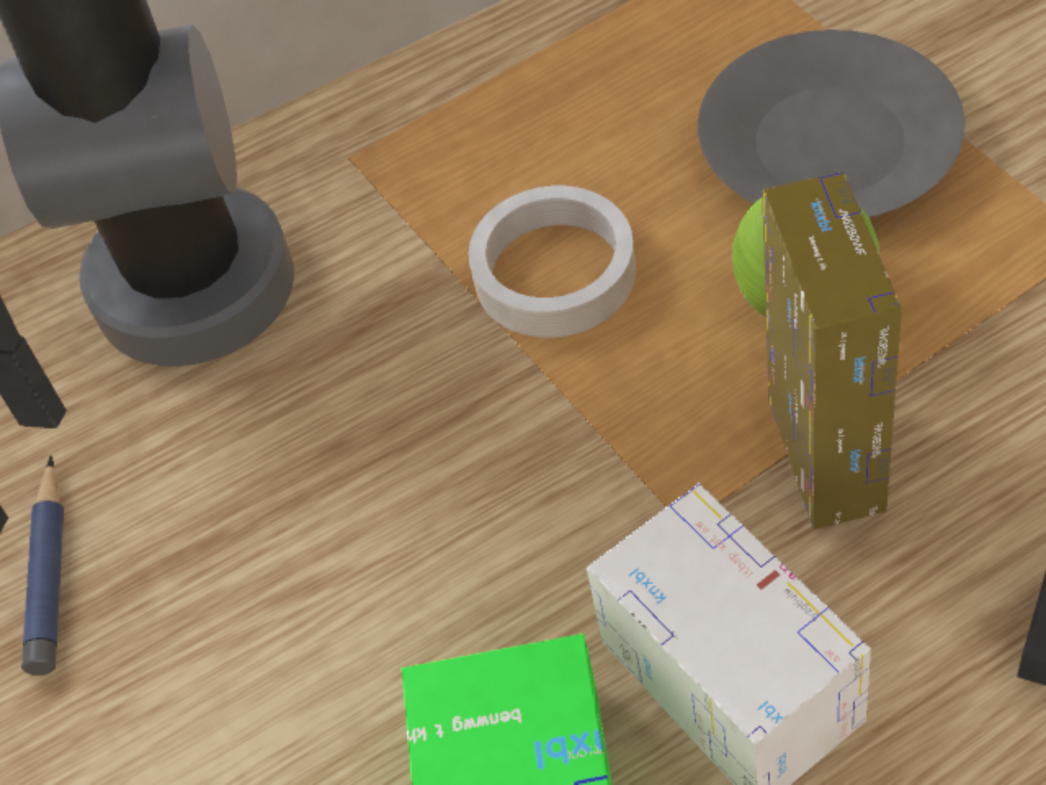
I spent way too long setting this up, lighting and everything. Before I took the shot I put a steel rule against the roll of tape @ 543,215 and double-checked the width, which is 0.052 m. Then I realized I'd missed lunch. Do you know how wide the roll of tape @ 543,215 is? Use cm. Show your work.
Physical size ≈ 5.2 cm (as stated)
Answer: 5.2 cm
